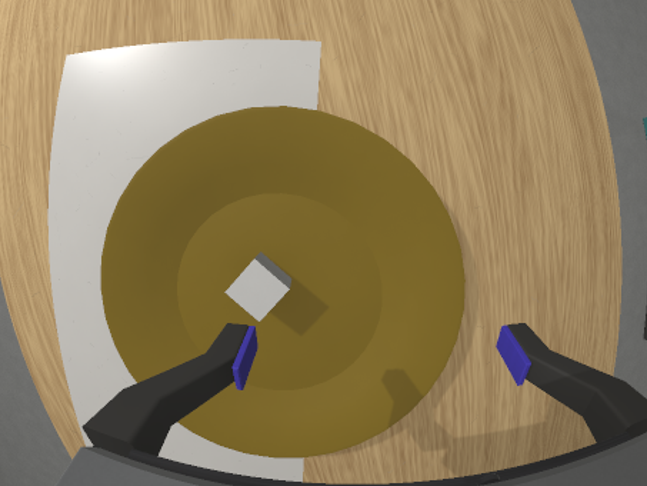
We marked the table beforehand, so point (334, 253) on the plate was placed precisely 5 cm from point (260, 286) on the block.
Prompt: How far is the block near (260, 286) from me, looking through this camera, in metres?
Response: 0.183

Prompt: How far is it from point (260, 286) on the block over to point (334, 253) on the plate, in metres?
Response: 0.05

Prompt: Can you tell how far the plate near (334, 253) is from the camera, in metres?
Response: 0.207

